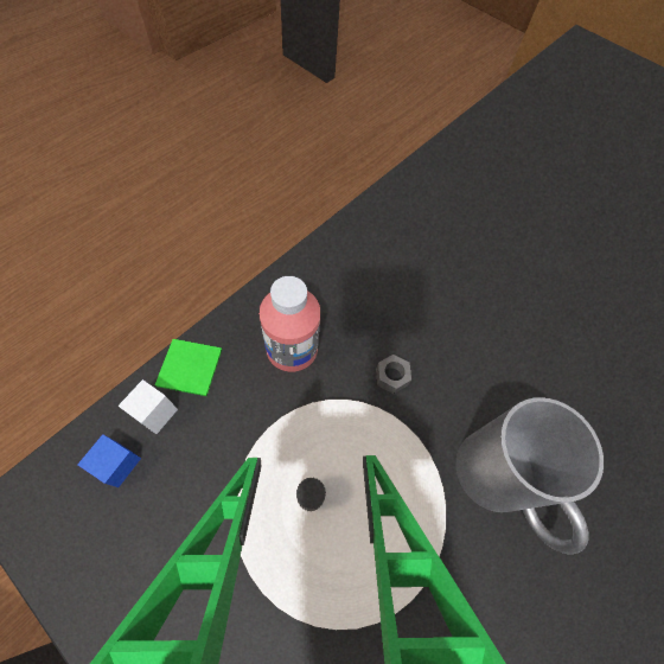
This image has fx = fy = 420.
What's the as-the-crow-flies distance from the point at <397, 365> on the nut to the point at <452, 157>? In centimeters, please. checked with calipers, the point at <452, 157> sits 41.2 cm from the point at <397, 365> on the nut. 41.2
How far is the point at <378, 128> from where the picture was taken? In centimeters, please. 220.9
